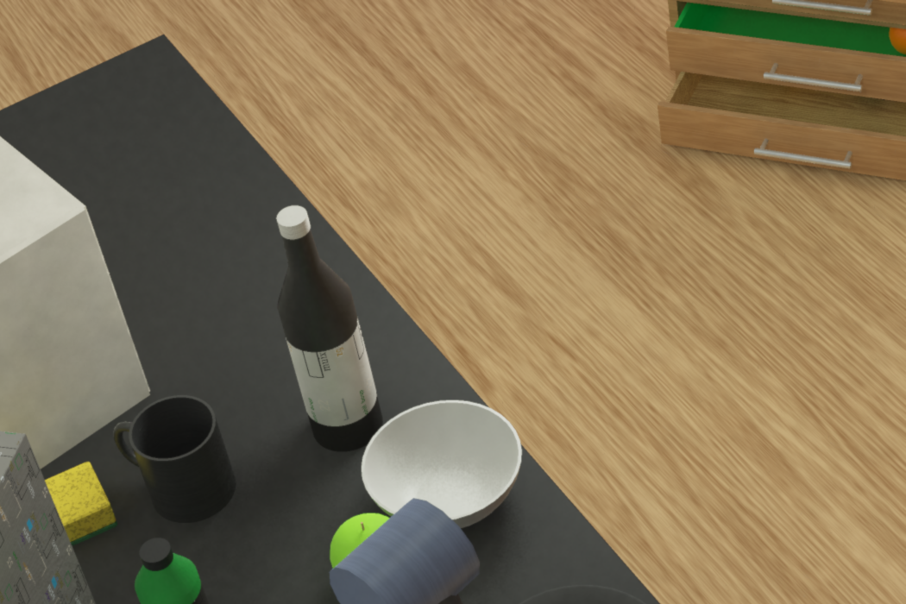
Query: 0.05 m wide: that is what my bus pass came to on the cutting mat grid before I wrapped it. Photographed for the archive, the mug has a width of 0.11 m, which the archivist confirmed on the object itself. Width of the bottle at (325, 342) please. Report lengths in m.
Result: 0.09
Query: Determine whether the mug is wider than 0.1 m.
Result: Yep
